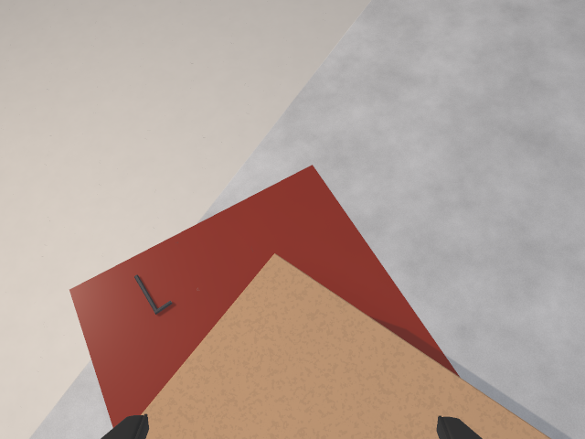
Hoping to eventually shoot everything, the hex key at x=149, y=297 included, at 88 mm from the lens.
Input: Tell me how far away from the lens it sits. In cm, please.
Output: 43.6
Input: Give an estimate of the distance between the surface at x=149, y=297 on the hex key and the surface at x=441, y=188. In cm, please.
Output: 27.2
